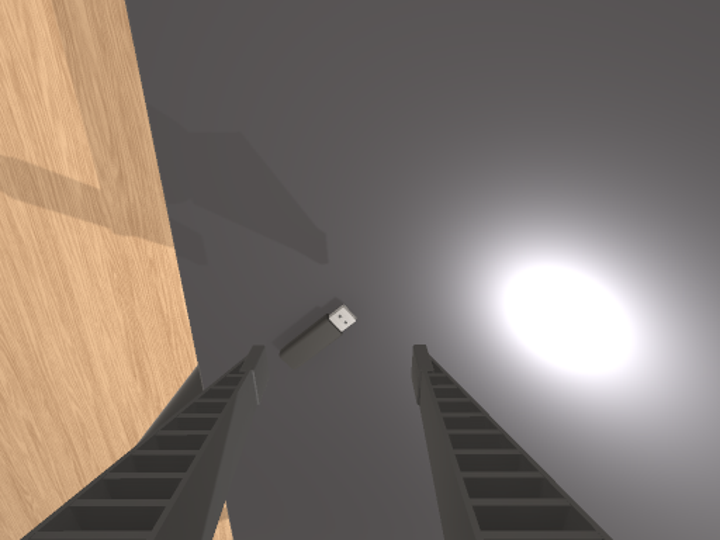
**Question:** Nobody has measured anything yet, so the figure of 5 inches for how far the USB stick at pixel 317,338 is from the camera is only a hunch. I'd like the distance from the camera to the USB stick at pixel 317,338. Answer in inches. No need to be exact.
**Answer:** 8 inches

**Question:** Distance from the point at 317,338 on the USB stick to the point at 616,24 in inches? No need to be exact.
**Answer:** 9 inches

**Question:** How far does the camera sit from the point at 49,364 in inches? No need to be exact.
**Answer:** 51 inches

